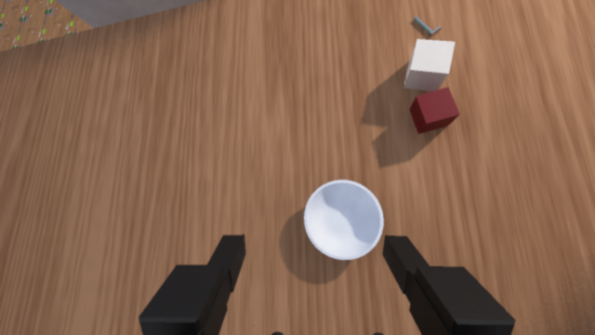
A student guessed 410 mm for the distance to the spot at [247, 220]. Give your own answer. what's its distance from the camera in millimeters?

305 mm

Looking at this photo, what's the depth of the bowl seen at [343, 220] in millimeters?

273 mm

